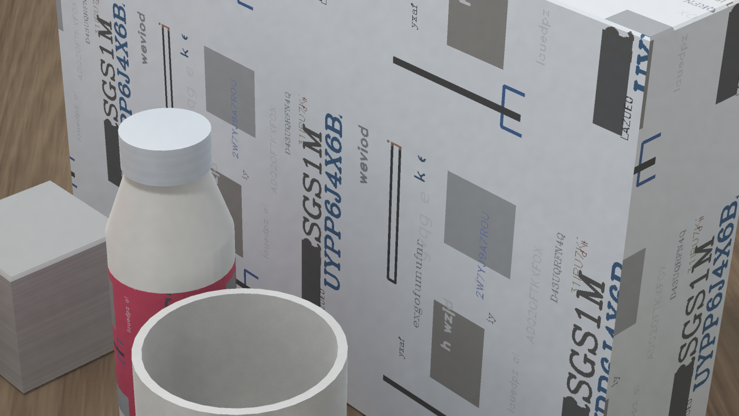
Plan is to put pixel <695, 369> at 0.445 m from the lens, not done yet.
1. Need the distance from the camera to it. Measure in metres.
0.501
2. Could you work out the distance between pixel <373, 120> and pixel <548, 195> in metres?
0.076
